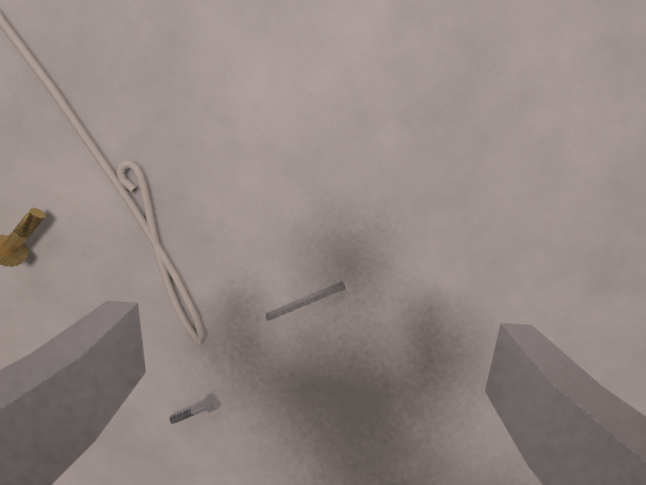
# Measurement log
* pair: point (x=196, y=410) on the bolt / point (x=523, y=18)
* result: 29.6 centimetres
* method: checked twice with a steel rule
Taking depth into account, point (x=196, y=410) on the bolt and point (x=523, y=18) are 29.6 centimetres apart.
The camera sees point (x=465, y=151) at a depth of 20.5 centimetres.
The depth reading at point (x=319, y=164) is 20.7 centimetres.
